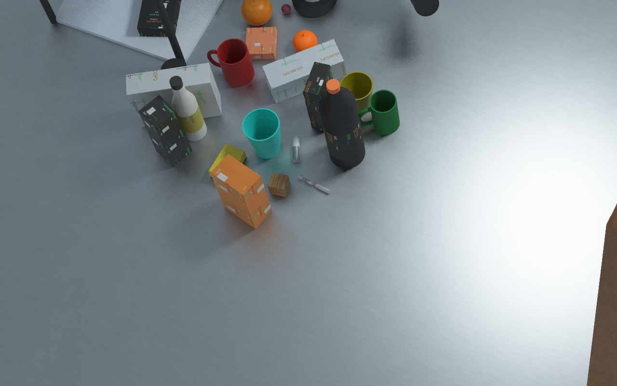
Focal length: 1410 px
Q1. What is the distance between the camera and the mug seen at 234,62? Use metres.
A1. 3.61 m.

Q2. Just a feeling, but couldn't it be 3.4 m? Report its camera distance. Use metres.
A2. 3.61 m.

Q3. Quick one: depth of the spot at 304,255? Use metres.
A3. 3.33 m.

